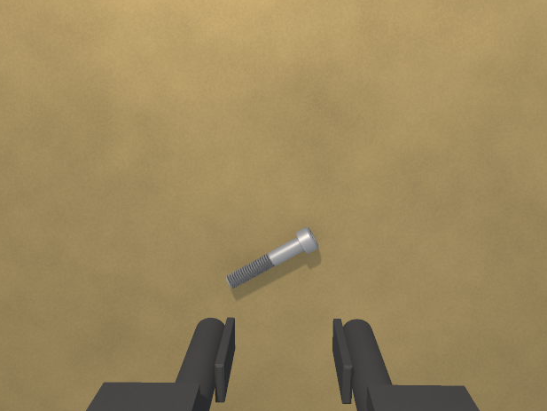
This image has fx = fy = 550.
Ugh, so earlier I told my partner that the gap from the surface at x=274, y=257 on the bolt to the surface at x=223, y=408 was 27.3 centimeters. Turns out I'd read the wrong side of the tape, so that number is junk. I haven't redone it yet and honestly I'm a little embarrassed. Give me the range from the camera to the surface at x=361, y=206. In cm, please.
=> 20.9
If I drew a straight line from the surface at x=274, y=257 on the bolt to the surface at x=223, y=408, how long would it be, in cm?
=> 7.2
